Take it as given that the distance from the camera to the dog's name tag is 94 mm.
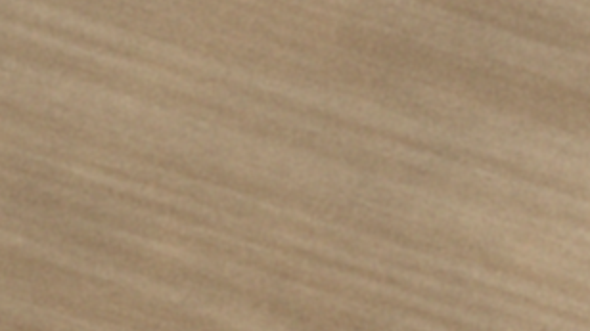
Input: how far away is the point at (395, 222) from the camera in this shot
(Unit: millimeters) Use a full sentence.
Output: In camera coordinates, the point at (395, 222) has a depth of 239 mm.
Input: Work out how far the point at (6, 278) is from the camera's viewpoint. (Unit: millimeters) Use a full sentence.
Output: The z-distance from the camera to the point at (6, 278) is 255 mm.
